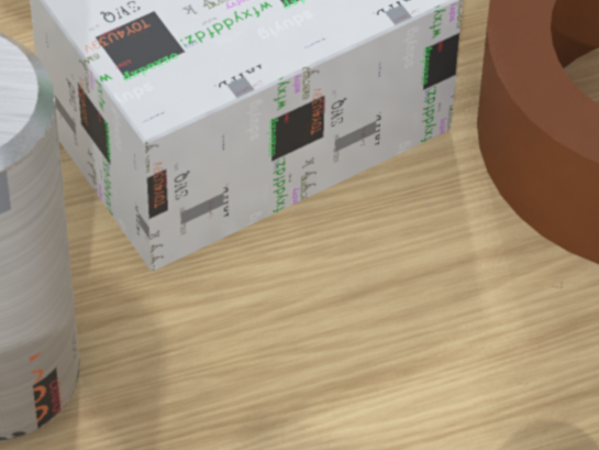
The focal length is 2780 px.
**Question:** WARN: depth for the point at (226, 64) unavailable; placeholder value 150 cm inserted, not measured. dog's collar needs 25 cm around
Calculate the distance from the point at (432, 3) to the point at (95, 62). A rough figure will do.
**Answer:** about 10 cm

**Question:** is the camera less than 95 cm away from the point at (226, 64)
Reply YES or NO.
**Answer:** YES

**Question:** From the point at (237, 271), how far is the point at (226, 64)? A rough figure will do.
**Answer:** about 7 cm

